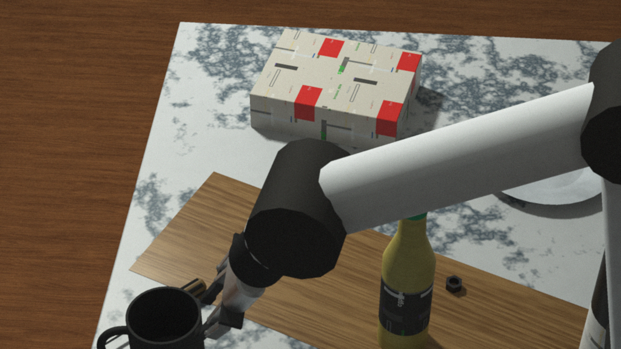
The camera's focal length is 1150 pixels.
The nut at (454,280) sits 144cm from the camera.
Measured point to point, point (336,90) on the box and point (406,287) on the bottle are 44cm apart.
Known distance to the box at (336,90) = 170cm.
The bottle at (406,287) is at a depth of 133cm.
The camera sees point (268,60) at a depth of 175cm.
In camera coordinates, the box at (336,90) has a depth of 170cm.
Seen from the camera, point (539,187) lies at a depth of 163cm.
